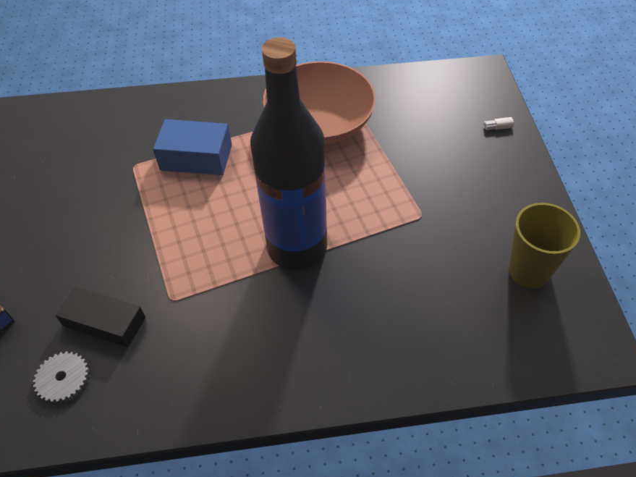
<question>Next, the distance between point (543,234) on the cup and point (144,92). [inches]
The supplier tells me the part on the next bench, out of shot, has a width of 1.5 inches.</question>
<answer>24.6</answer>
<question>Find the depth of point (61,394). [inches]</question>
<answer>27</answer>
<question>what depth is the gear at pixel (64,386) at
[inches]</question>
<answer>27.2</answer>
